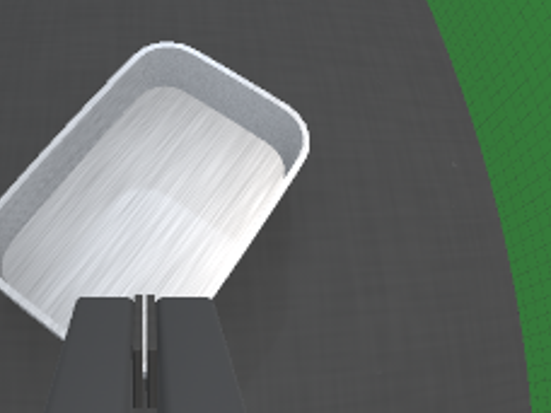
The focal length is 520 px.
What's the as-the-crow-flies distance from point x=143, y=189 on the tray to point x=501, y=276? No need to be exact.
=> ~25 centimetres
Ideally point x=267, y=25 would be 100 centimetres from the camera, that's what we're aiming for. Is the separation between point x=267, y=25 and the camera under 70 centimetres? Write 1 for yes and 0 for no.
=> 1
